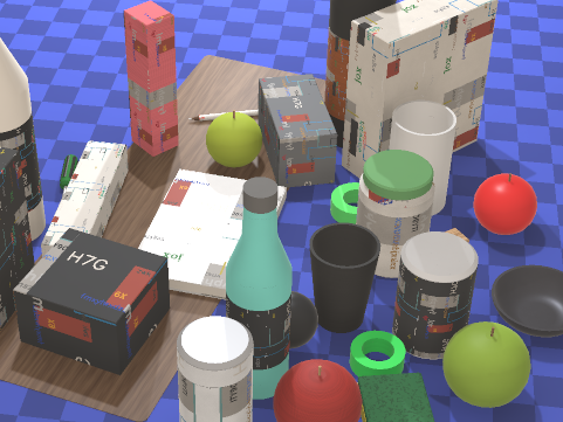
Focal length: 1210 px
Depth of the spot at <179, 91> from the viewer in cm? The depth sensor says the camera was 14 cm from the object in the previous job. 157 cm
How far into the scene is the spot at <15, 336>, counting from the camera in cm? 121 cm
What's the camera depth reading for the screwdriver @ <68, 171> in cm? 141 cm
